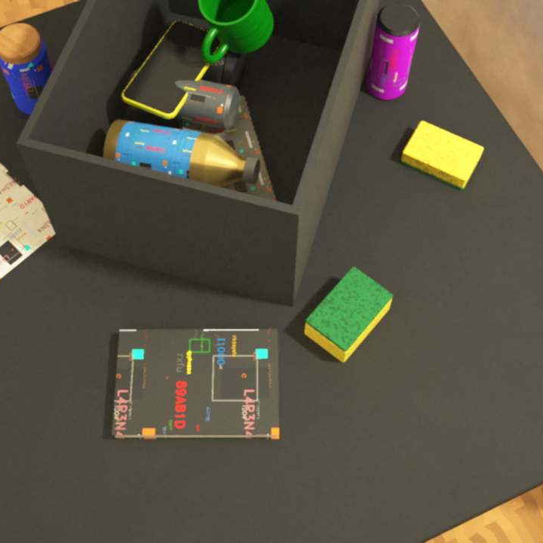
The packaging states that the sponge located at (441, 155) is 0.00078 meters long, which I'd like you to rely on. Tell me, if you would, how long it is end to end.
That 0.00078 meters doesn't fit this picture. I'd estimate 0.088 meters.
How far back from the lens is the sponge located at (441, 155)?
1.145 meters
